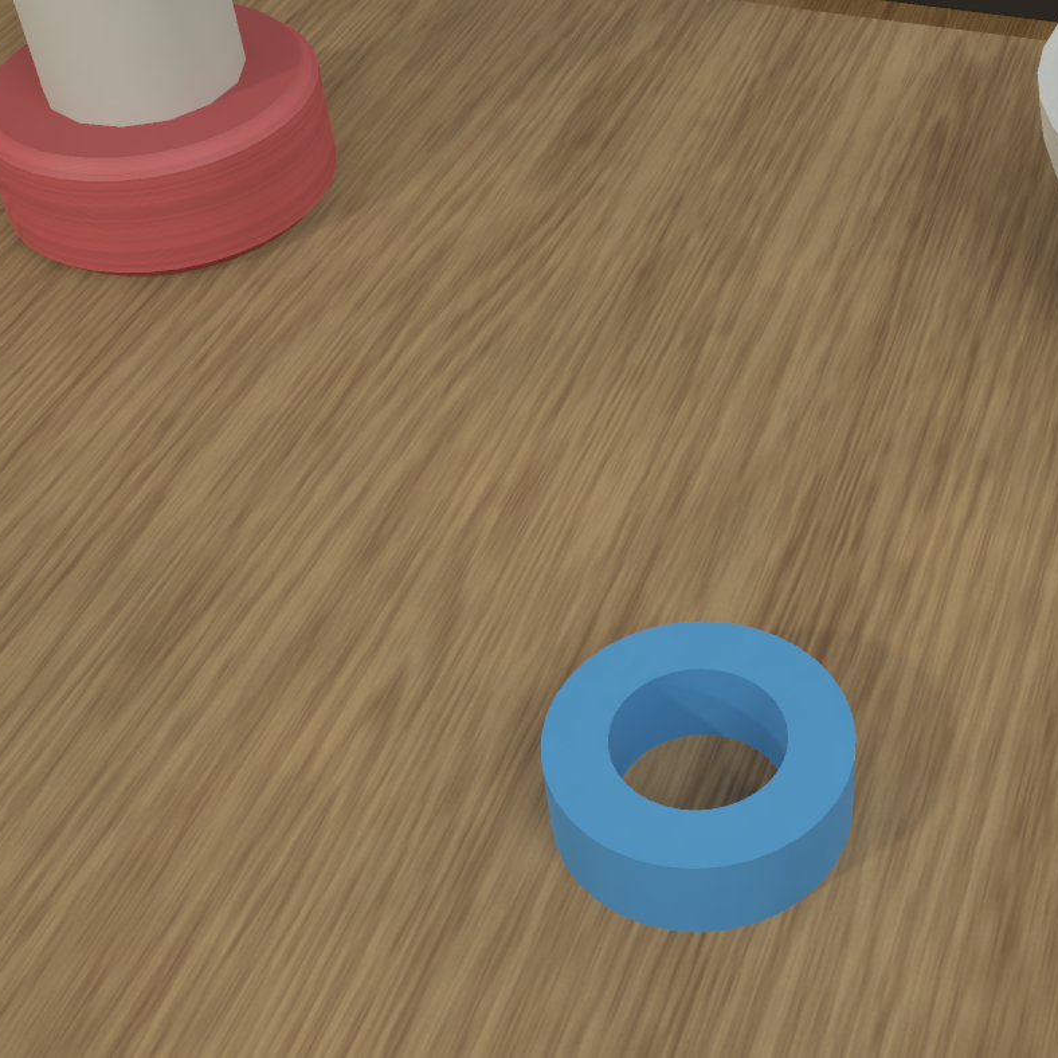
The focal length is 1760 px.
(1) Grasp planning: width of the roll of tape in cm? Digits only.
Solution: 5.4
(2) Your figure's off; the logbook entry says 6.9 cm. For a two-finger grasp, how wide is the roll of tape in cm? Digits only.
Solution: 6.9
